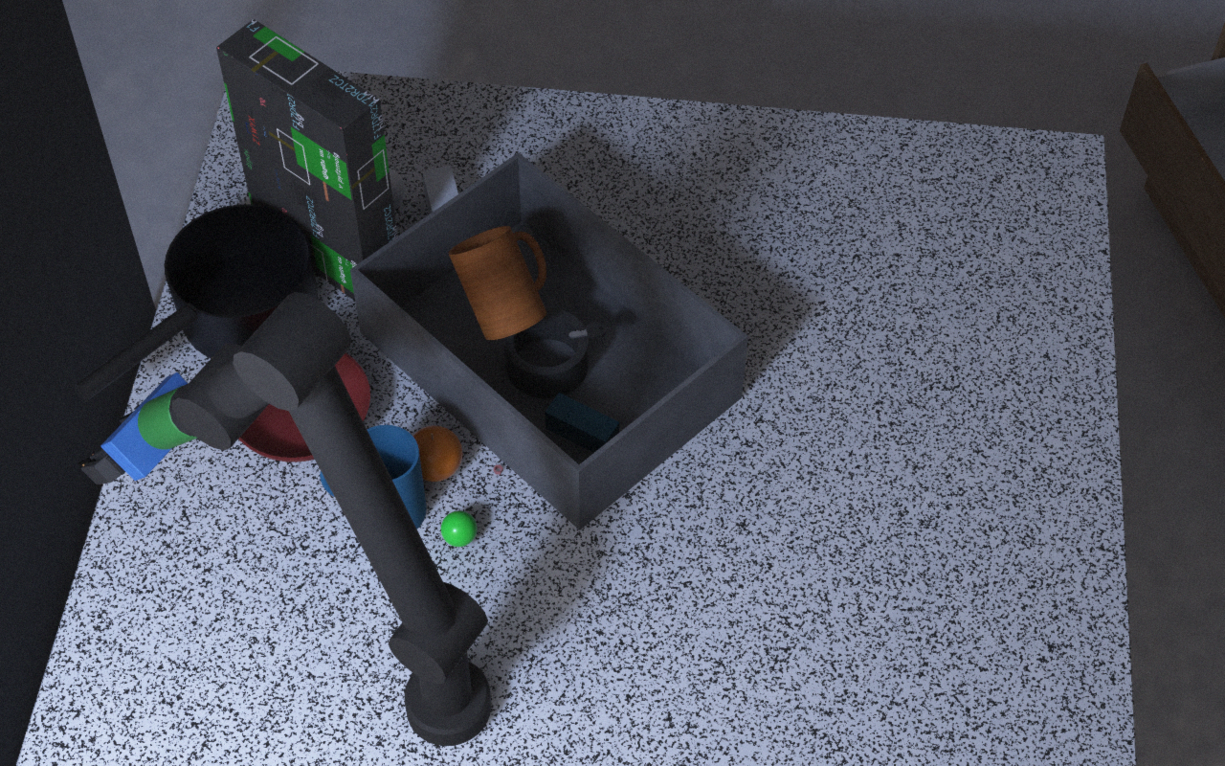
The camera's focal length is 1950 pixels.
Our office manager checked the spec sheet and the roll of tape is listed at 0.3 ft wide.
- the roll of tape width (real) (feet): 0.3
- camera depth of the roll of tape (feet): 7
